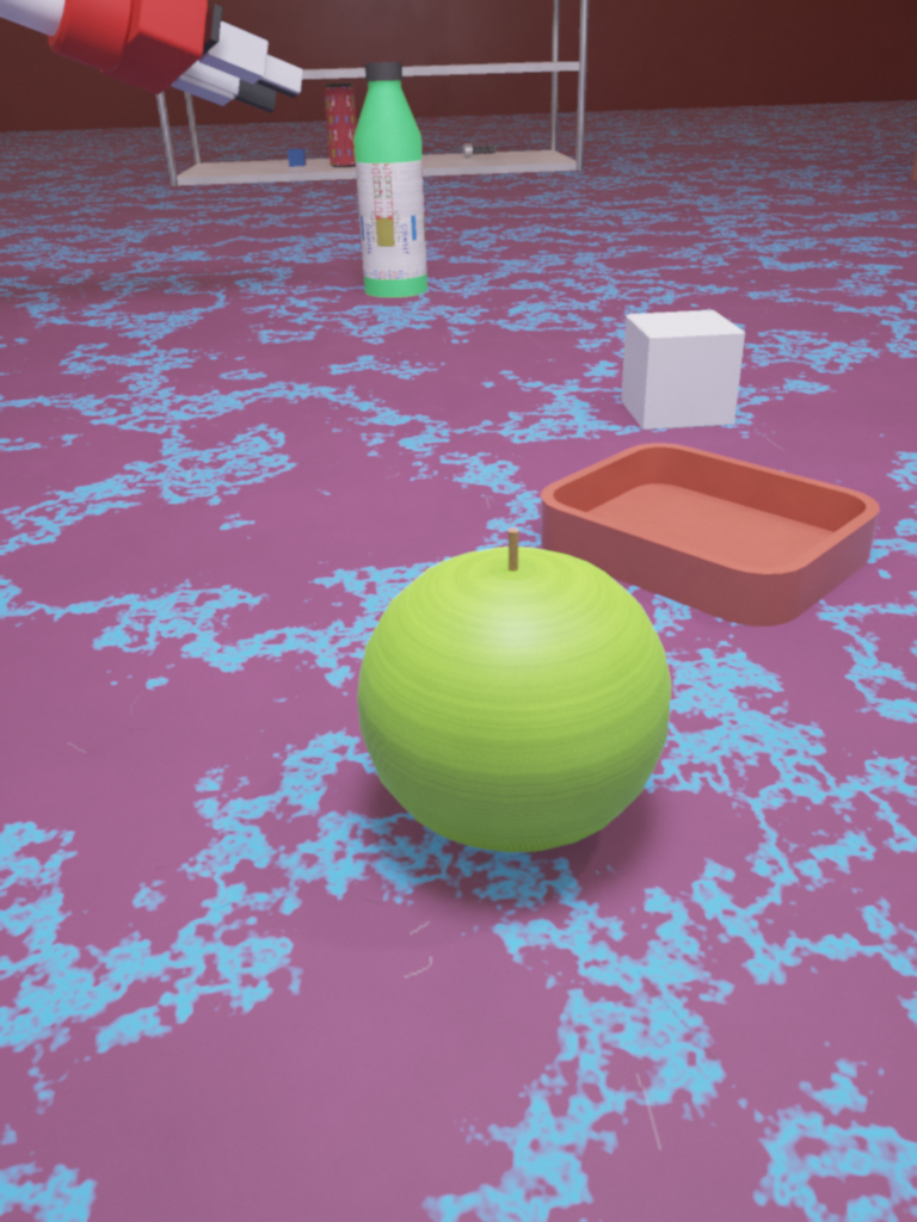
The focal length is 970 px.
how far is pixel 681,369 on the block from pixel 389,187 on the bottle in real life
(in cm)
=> 39.9
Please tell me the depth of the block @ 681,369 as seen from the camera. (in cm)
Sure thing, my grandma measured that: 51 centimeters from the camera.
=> 51
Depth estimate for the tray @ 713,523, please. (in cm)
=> 41.2
